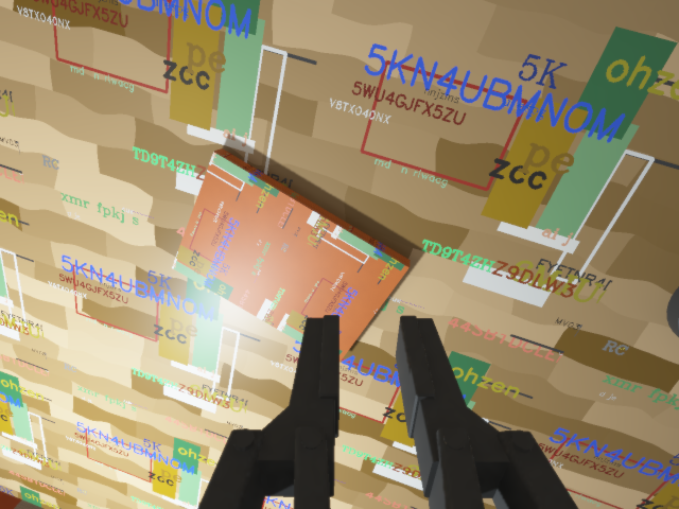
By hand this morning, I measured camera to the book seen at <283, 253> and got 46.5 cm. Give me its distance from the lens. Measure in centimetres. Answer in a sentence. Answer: The range from the camera to the book seen at <283, 253> is 46.5 cm.
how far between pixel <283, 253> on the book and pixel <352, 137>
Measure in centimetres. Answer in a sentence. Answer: Measured point to point, pixel <283, 253> on the book and pixel <352, 137> are 16.2 cm apart.
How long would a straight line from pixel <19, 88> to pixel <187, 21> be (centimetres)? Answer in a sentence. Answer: Between pixel <19, 88> and pixel <187, 21>, the distance is 25.2 cm.
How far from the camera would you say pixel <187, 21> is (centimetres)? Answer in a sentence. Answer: Pixel <187, 21> sits 39.8 cm from the camera.
